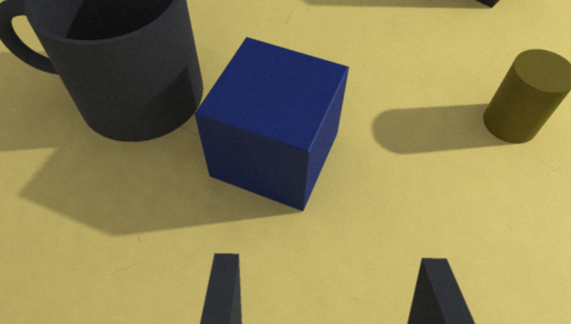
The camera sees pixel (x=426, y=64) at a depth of 13in.
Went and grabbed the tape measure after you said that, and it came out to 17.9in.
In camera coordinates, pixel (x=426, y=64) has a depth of 17.9in.
